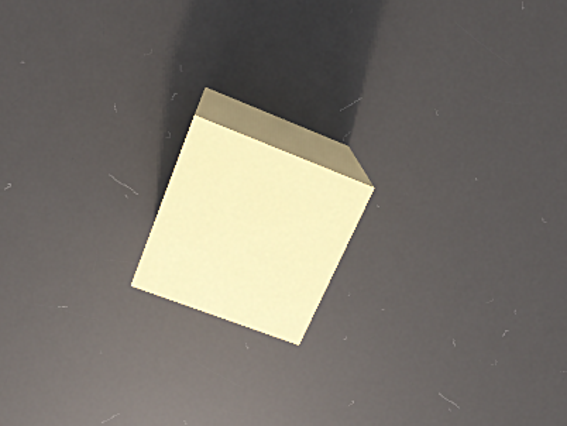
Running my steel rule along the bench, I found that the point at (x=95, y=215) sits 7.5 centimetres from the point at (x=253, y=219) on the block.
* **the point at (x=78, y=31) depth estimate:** 21.9 centimetres
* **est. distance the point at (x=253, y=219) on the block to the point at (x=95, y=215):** 7.5 centimetres
